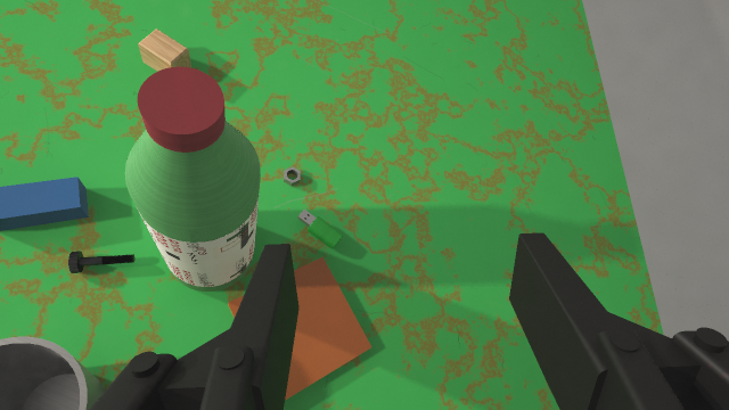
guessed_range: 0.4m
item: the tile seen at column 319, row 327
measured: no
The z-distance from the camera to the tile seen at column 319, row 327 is 0.32m.
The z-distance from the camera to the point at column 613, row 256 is 0.42m.
